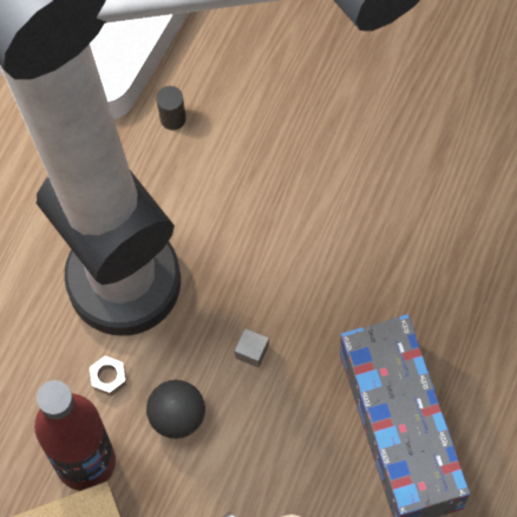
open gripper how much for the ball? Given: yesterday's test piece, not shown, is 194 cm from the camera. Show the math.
Distance ≈ 168.1 cm
Endpoints: (146, 409), (204, 409)
Span in the image = 204 - 146 = 58 px
Focal length ≈ 1750 px
Physical span = distance * span in the image / focal length = 168.1 * 58 / 1750 = 5.6 cm
